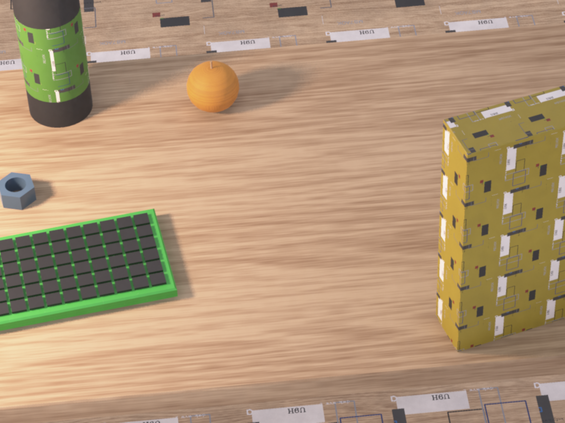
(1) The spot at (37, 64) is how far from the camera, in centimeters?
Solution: 225 centimeters, roughly.
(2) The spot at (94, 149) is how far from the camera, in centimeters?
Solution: Close to 229 centimeters.
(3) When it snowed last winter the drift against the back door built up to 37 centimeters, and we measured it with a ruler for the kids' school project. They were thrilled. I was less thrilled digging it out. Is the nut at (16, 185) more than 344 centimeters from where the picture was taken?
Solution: No.
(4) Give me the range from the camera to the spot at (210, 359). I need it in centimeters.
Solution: Close to 205 centimeters.
